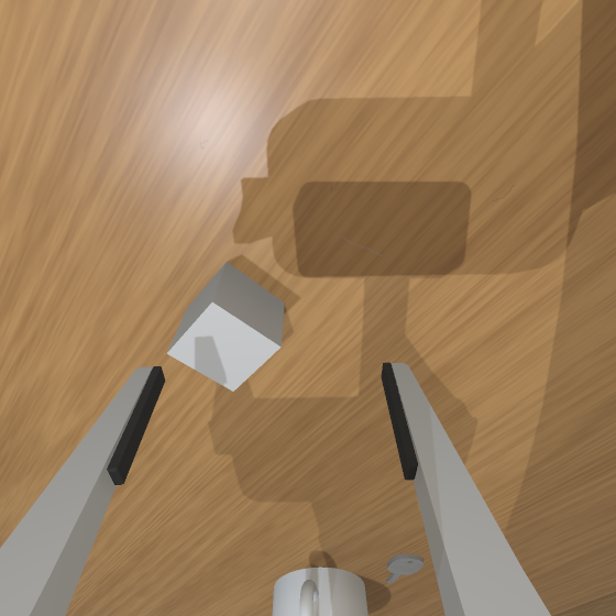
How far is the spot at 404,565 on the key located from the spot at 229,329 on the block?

Roughly 290 mm

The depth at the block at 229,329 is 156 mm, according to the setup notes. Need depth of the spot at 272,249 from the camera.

Roughly 173 mm

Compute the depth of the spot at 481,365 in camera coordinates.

Roughly 212 mm

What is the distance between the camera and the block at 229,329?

156 mm

